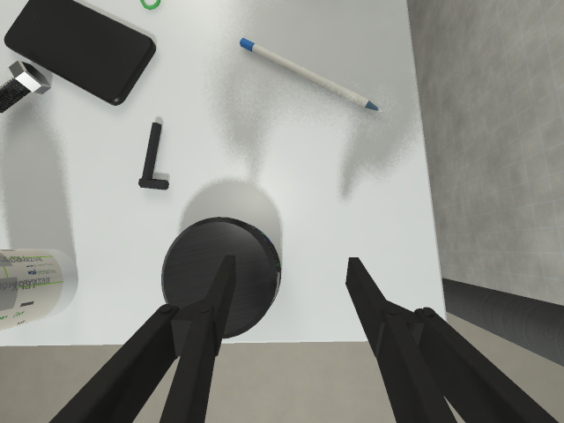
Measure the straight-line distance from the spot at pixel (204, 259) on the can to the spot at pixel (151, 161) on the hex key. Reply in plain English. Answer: That's roughly 4.3 inches.
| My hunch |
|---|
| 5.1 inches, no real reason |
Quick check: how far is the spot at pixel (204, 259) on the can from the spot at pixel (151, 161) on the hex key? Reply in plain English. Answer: 4.3 inches
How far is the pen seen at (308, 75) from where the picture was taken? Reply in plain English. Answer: Its depth is about 9.1 inches.
